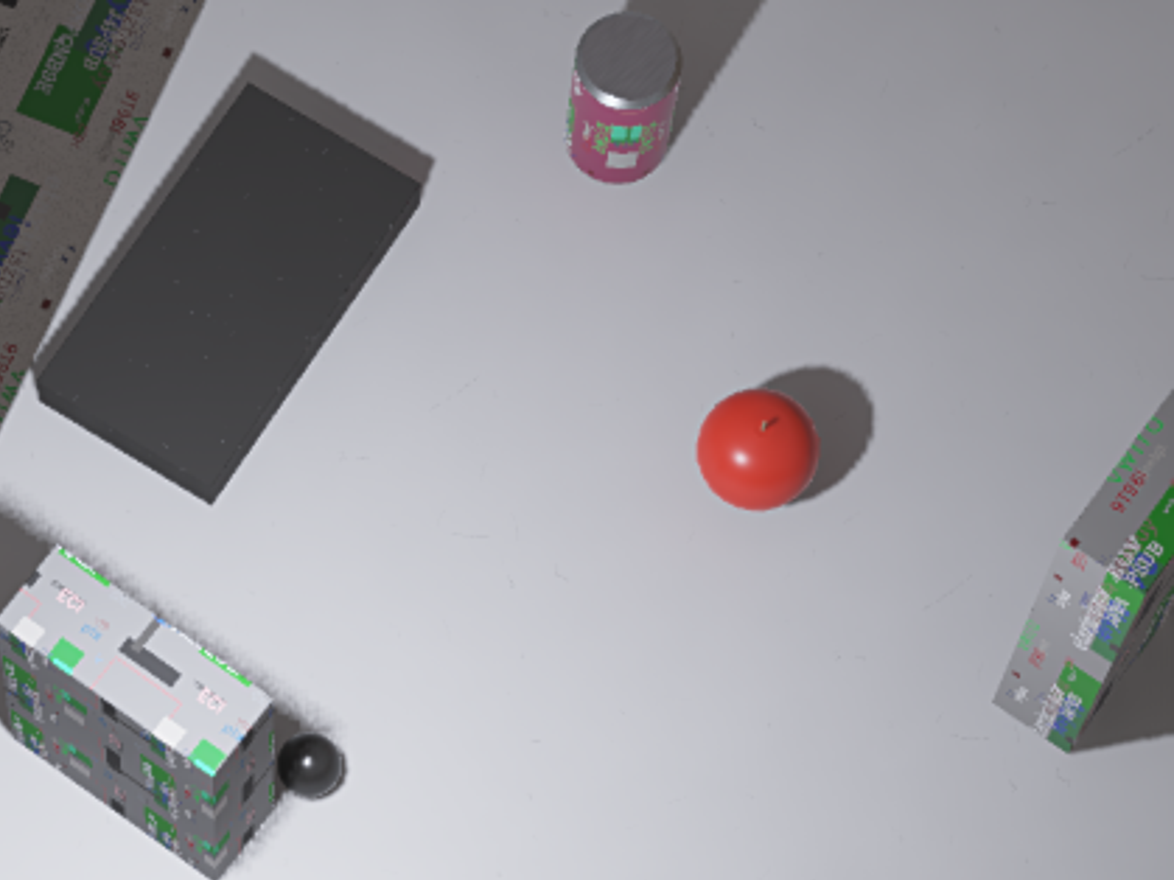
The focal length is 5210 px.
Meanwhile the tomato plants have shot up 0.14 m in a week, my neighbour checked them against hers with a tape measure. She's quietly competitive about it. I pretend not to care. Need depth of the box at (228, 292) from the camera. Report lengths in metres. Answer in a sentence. The box at (228, 292) is at a depth of 3.25 m.
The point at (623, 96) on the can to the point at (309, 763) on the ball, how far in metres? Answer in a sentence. From the point at (623, 96) on the can to the point at (309, 763) on the ball it is 0.45 m.
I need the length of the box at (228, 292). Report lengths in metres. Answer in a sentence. Along its longest axis, the box at (228, 292) measures 0.25 m.
